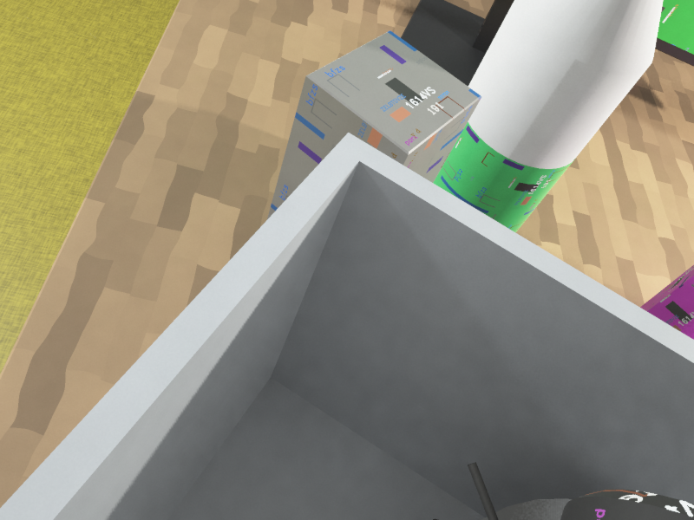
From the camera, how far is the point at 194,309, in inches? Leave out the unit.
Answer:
7.7
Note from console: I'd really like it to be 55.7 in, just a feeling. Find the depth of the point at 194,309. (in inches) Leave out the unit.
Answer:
7.7
